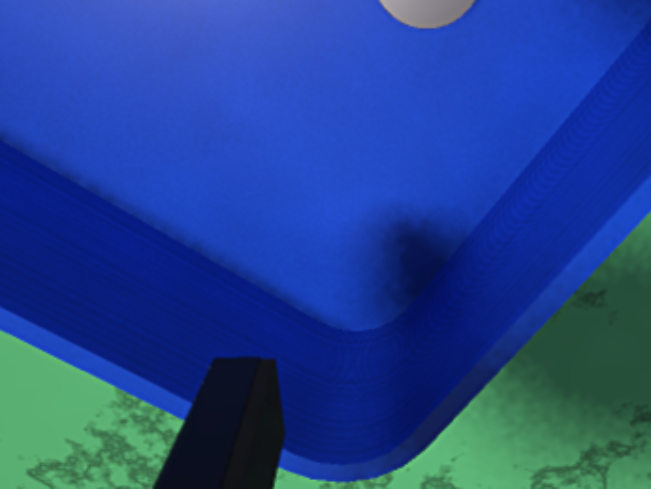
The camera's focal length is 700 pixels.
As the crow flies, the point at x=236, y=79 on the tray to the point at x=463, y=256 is 6.4 cm.
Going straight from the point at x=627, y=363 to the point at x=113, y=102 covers 14.2 cm.
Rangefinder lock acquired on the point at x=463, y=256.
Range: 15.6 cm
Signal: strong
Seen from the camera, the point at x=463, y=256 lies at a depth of 15.6 cm.
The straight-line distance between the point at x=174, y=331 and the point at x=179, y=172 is 3.7 cm.
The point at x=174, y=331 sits 14.5 cm from the camera.
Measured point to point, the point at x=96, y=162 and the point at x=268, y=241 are 4 cm apart.
